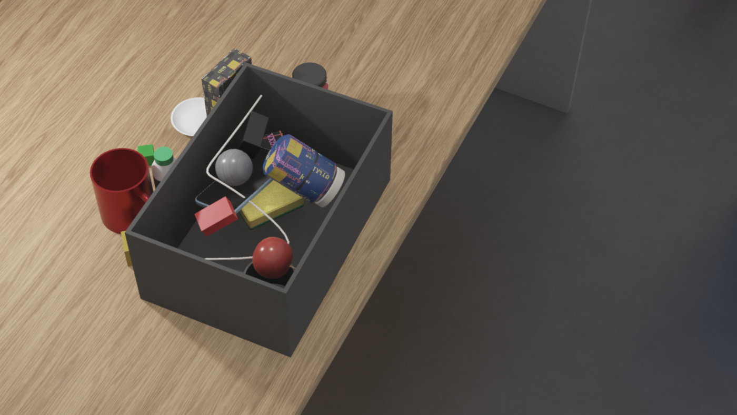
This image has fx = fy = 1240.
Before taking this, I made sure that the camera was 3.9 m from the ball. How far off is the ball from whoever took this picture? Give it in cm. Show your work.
Distance = 390.0 cm (from the question)
Answer: 390.0 cm
